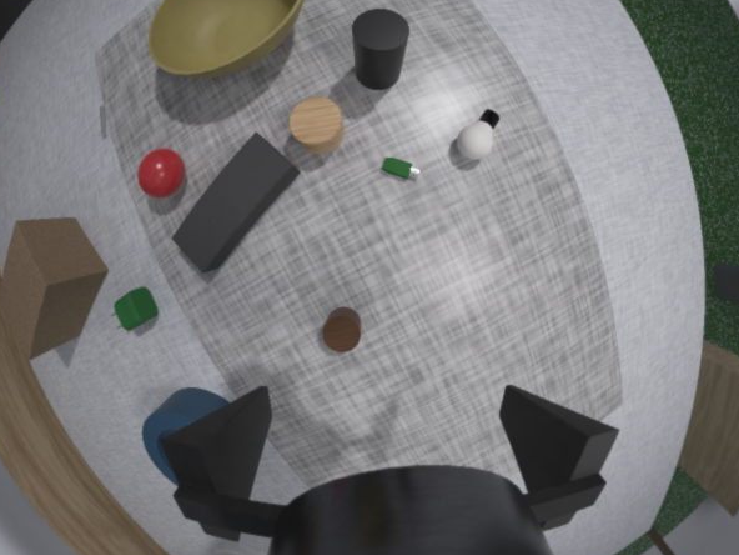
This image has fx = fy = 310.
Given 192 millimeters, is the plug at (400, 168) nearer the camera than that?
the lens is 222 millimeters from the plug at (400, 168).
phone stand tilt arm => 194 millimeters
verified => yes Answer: no
